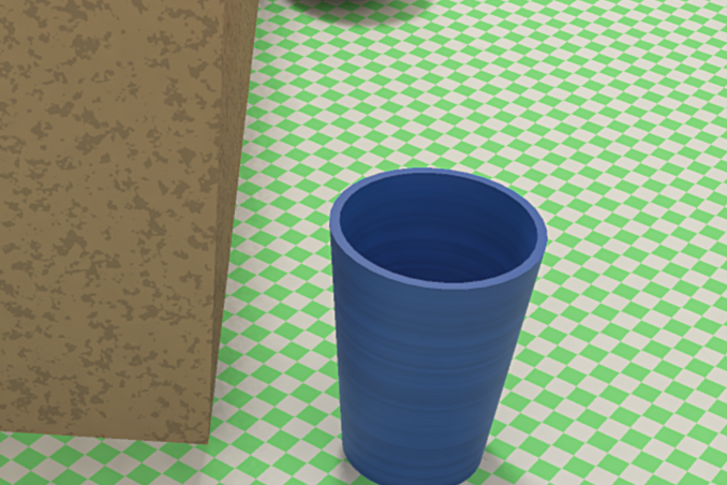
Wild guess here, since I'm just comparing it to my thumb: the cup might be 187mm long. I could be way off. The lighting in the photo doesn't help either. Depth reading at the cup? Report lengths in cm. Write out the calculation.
Physical span ≈ 9.9 cm
Endpoints: (363, 474), (456, 171)
Span in pixels = √((456 − 363)² + (474 − 171)²) = 317 px
Focal length ≈ 1840 px
Distance = focal length × physical span / span in pixels = 1840 × 9.9 / 317 = 57.5 cm
